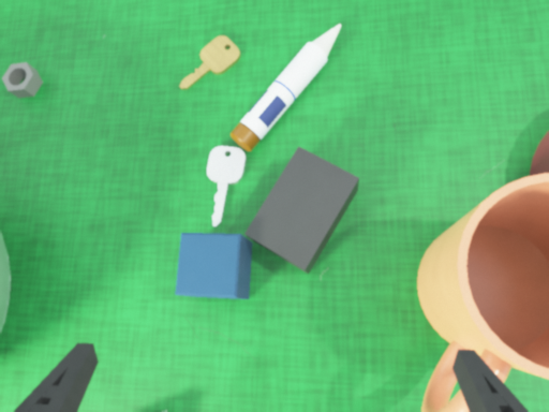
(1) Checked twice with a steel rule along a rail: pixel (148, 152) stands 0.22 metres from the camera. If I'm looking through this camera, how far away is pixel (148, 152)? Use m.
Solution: 0.22 metres
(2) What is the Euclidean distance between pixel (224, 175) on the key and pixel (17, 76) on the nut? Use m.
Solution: About 0.13 metres
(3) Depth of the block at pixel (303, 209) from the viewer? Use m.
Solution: About 0.18 metres
